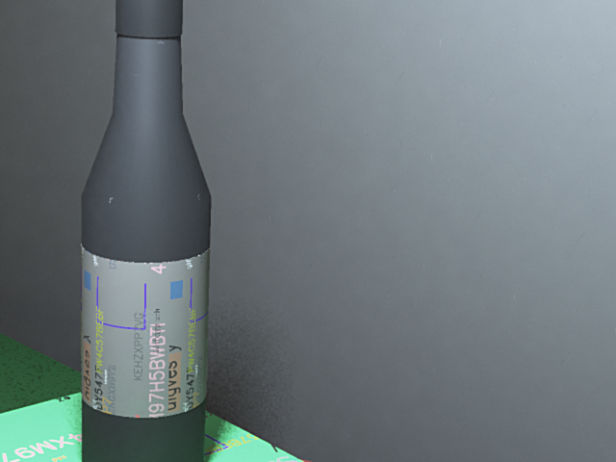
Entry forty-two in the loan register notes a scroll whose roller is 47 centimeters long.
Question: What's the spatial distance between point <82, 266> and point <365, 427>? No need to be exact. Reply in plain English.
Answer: 33 centimeters

